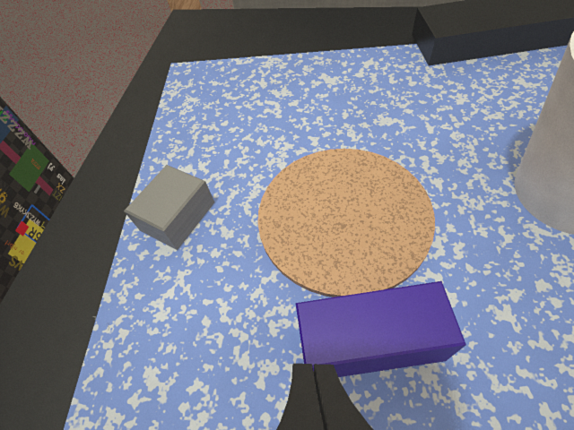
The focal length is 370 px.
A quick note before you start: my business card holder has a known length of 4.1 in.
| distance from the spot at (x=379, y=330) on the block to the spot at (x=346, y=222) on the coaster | 2.8 in |
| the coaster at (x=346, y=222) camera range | 8 in |
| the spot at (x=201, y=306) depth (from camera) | 7.4 in |
